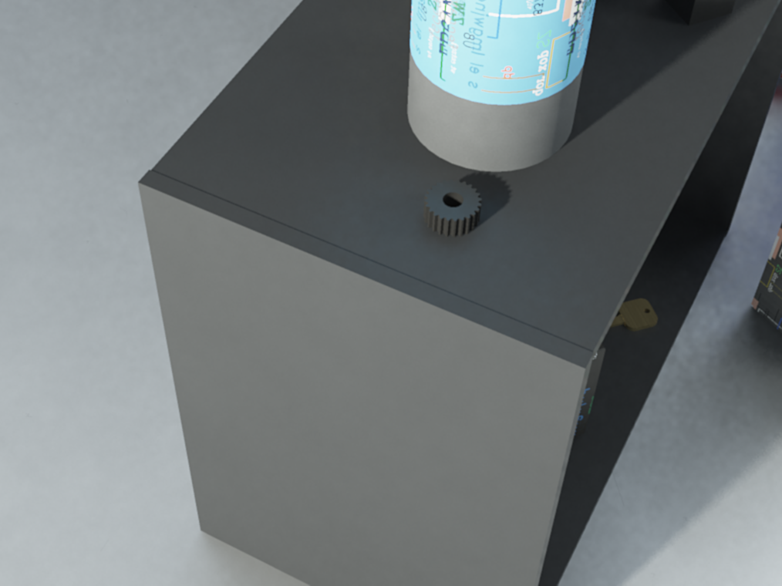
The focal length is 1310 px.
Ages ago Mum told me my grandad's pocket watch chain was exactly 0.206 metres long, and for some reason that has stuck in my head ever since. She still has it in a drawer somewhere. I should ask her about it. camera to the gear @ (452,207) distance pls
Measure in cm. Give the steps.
Actual size ≈ 2.3 cm
Edge pixels: (424, 205), (479, 211)
Size in the image = √((479 - 424)² + (211 - 205)²) = 55 px
Depth = focal length × actual size / size in the image = 1310 × 2.3 / 55 = 54.8 cm
